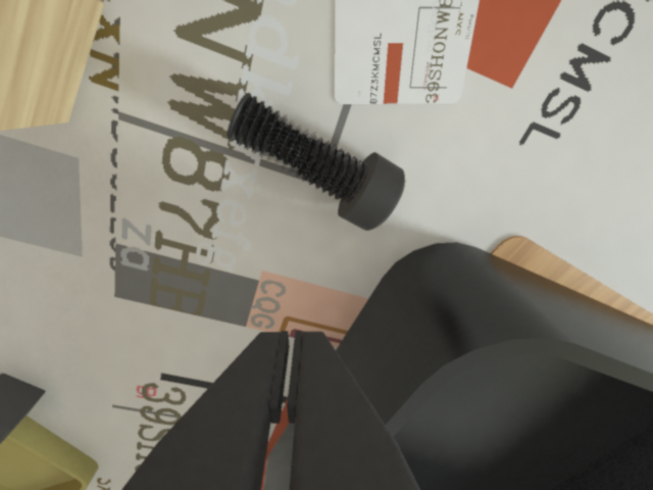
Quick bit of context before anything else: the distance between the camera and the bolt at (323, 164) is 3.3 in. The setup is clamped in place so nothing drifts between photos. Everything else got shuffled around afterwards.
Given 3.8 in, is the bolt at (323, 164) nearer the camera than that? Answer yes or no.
yes
